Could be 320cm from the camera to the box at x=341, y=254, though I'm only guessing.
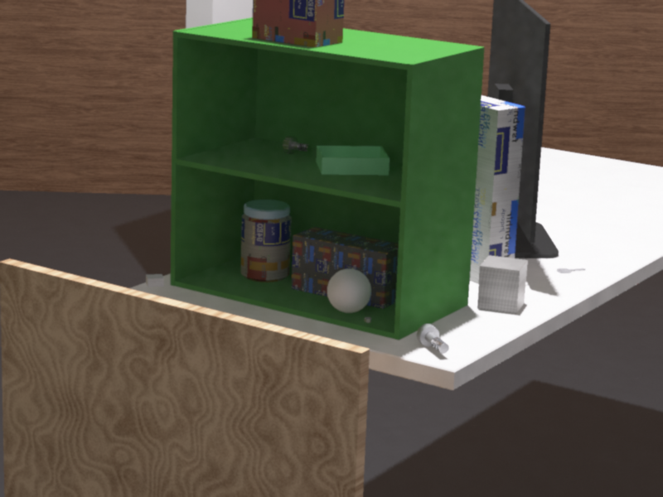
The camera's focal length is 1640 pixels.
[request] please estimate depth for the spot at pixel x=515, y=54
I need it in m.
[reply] 2.85 metres
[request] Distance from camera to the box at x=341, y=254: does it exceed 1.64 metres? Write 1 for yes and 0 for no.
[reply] 1
